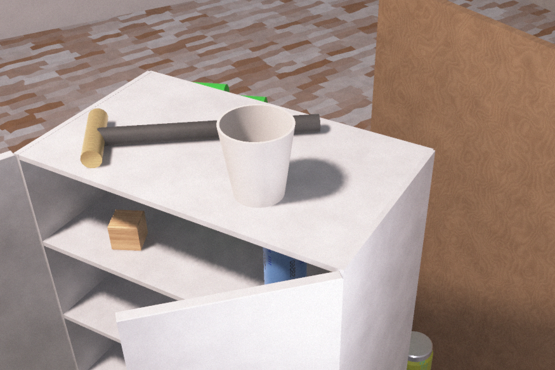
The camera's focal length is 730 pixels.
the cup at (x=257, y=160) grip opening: 0.077 metres
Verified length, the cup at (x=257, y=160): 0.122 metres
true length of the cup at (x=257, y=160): 0.122 metres
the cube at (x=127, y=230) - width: 0.055 metres
